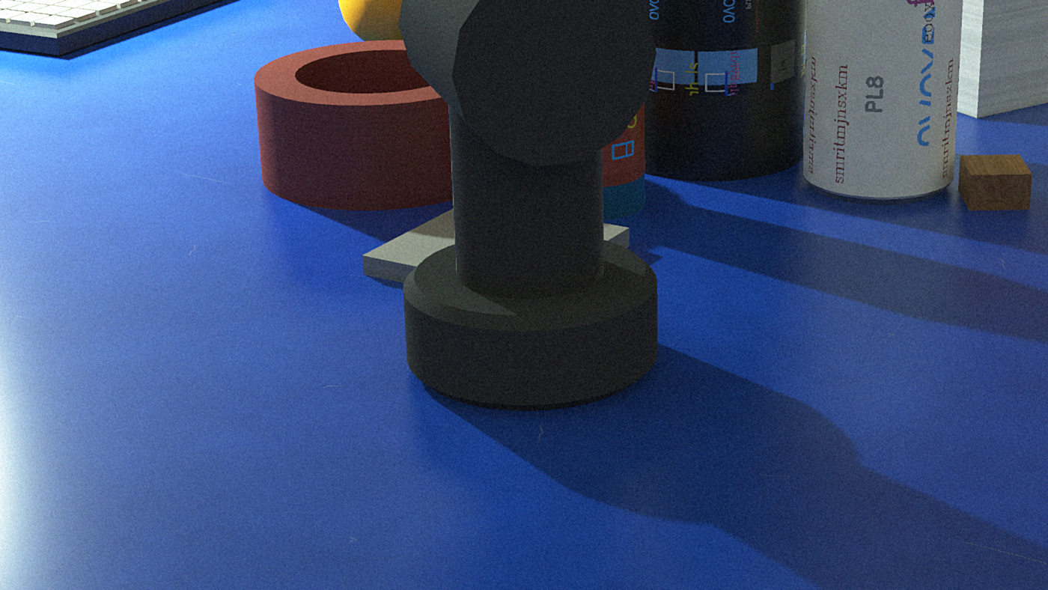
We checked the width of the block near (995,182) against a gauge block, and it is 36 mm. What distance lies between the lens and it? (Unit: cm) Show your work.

True size = 3.6 cm (from the question)
Edge pixels: (958, 182), (1031, 182)
Apparent size = 1031 - 958 = 73 px
Focal length ~ 1960 px
Depth = focal length * true size / apparent size = 1960 * 3.6 / 73 = 96.7 cm
